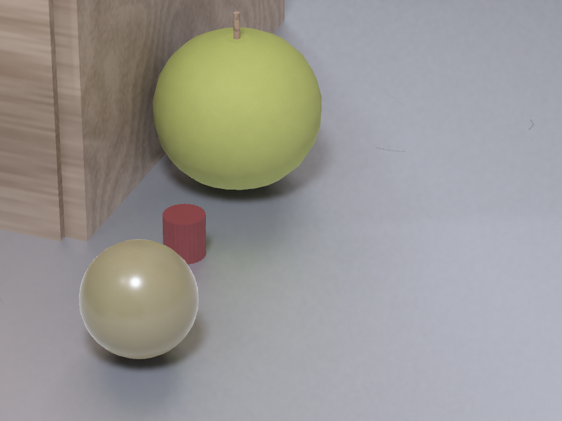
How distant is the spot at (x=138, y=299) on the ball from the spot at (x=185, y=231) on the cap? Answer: About 7.6cm
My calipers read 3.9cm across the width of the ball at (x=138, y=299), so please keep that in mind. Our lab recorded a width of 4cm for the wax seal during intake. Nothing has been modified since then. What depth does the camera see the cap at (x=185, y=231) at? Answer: About 80.2cm
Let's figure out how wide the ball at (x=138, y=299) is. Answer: 3.9cm
